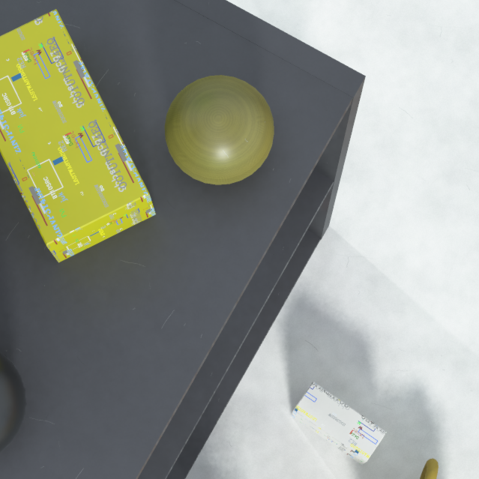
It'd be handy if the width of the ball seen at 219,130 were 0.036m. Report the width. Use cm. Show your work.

Depth ≈ 113.7 cm
Edges: (167, 146), (271, 114)
Size in the image = √((271 - 167)² + (146 - 114)²) = 109 px
Focal length ≈ 1910 px
Actual size = depth × size in the image / focal length = 113.7 × 109 / 1910 = 6.5 cm
